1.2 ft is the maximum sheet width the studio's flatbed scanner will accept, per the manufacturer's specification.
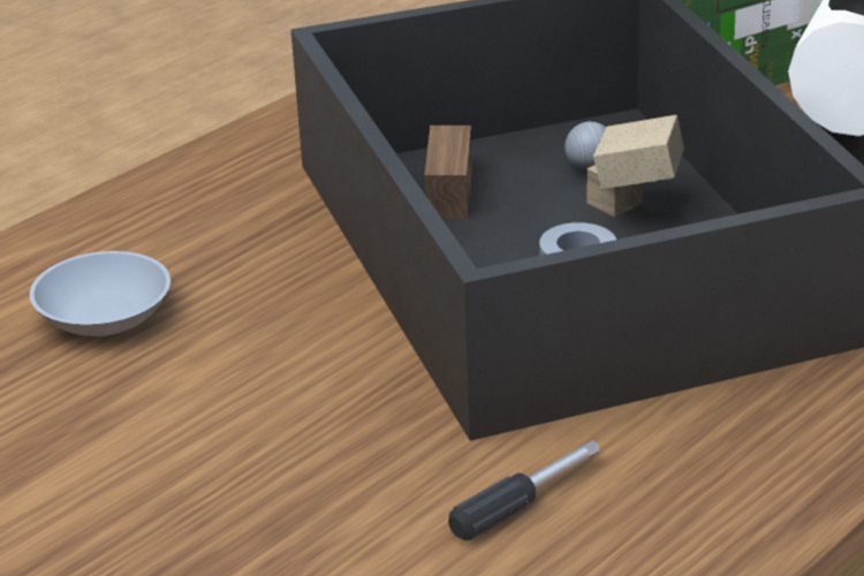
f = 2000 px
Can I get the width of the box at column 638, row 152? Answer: 0.2 ft
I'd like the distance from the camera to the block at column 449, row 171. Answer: 4.9 ft
